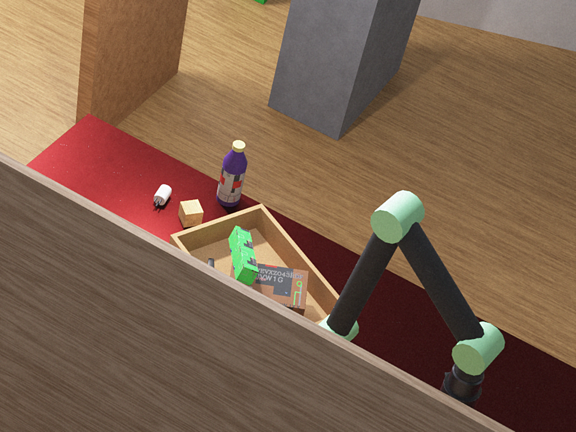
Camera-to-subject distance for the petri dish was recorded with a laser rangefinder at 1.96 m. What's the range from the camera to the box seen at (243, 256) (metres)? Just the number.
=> 2.59
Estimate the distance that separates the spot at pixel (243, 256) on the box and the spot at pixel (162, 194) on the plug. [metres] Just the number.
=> 0.34
